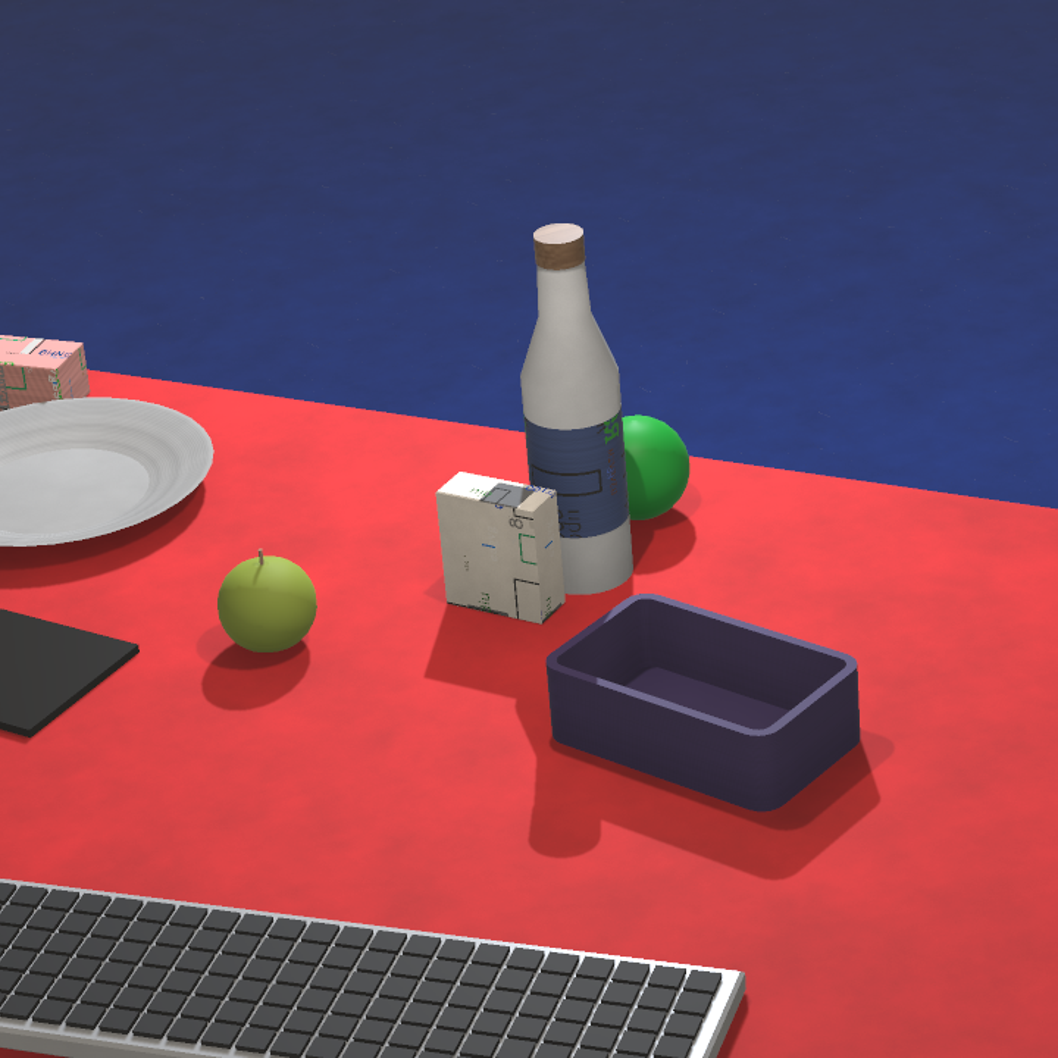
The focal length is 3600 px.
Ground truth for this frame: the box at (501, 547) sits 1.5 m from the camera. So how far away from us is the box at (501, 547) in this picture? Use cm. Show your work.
Depth ≈ 150.0 cm (your figure)
No estimate is needed, so the answer is 150.0 cm.
